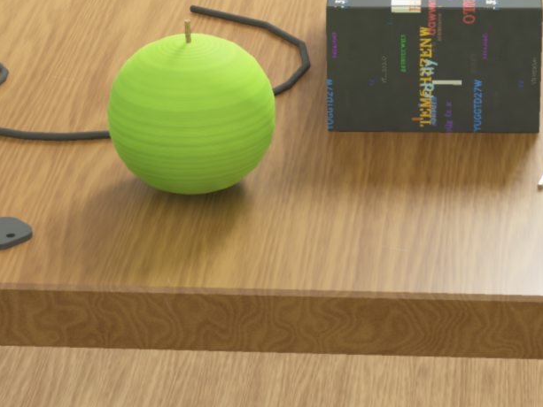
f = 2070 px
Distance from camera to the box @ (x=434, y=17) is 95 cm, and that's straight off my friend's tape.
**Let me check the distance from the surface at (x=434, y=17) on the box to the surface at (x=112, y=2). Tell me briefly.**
25 cm

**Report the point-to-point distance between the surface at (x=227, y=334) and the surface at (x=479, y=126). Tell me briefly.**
19 cm

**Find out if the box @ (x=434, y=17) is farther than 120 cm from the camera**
no

